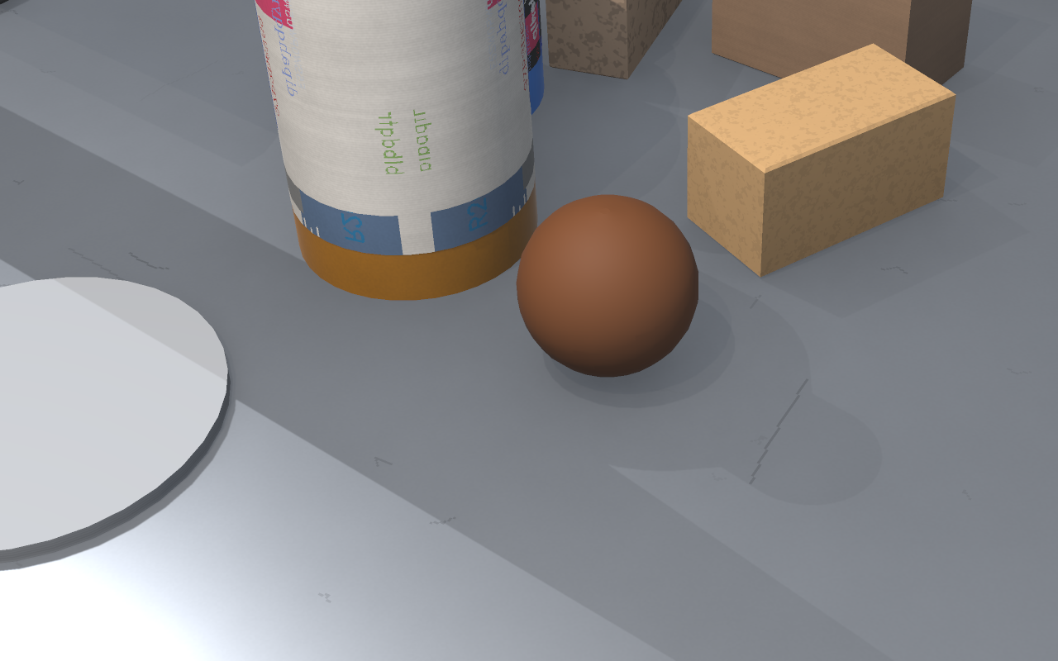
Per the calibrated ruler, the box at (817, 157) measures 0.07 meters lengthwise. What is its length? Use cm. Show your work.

Real span ≈ 7.0 cm (given)
There's nothing to calculate: the length is 7.0 cm.
